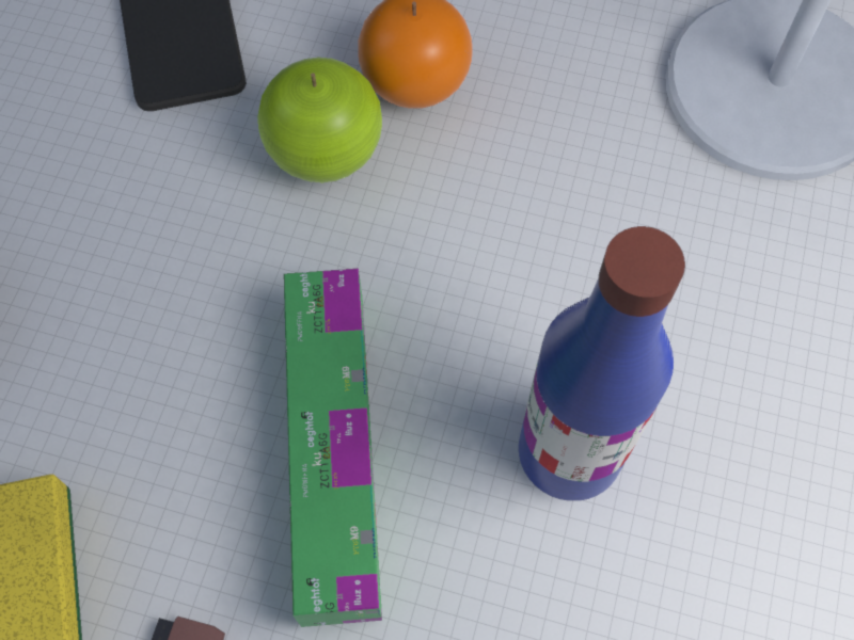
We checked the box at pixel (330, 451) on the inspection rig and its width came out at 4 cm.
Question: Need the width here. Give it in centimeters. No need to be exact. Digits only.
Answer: 4

